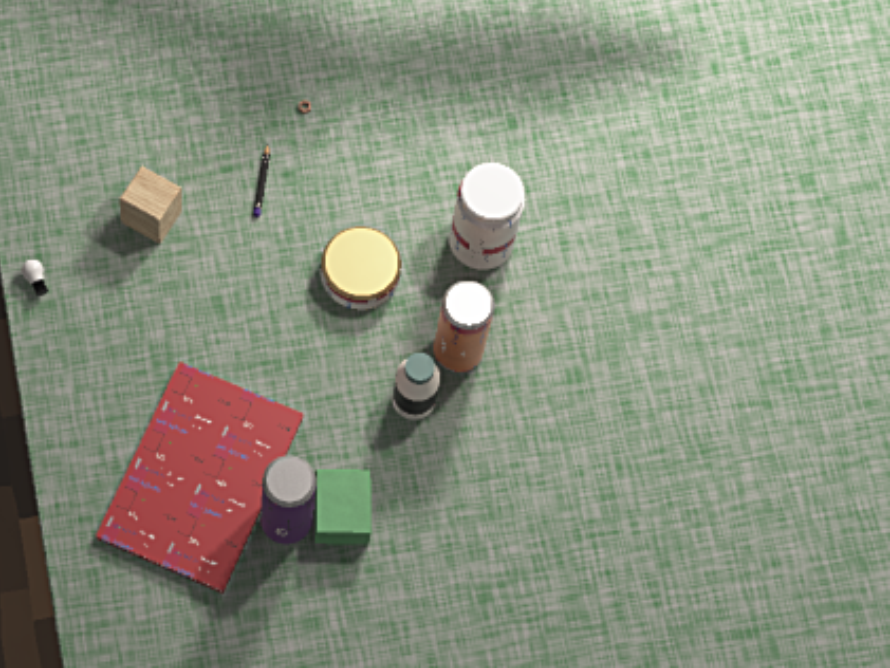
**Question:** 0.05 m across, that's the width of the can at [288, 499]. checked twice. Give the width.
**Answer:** 0.05 m

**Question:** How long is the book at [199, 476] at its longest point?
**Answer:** 0.21 m

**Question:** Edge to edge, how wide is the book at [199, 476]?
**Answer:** 0.14 m

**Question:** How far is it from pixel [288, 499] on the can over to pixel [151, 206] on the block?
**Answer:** 0.38 m

